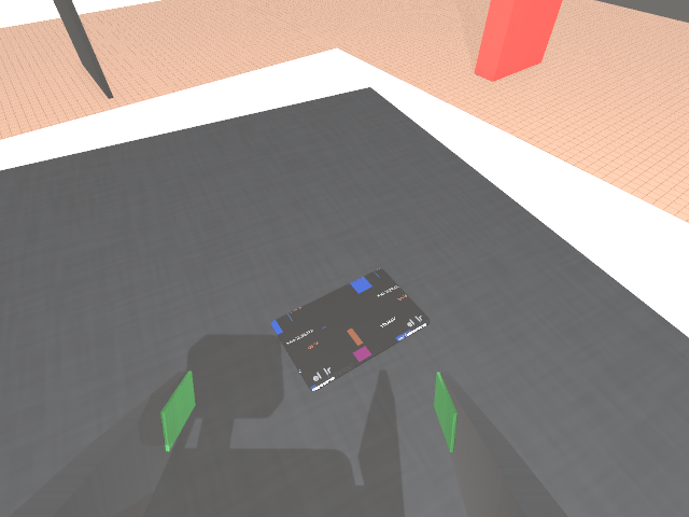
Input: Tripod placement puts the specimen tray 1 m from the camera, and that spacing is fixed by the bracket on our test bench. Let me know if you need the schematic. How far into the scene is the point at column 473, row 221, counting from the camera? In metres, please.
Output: 0.315 m
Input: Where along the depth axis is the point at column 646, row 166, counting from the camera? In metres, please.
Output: 1.925 m
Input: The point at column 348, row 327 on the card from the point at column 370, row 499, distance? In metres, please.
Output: 0.093 m
